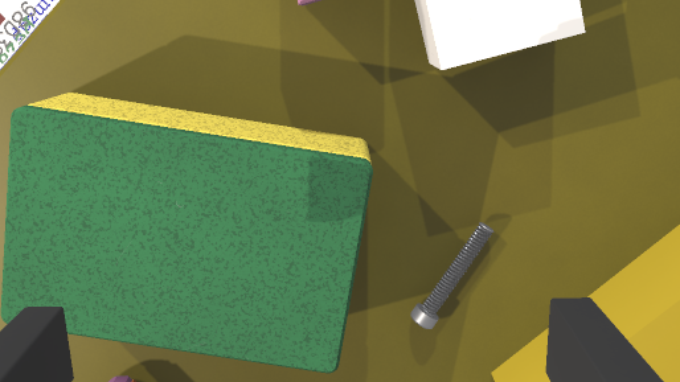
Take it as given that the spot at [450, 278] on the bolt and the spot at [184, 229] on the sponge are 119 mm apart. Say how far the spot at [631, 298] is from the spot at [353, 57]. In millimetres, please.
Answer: 153 mm
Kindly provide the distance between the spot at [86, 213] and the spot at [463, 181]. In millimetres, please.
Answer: 155 mm
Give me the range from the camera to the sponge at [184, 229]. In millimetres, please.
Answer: 258 mm
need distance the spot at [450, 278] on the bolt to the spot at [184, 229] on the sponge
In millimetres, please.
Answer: 119 mm
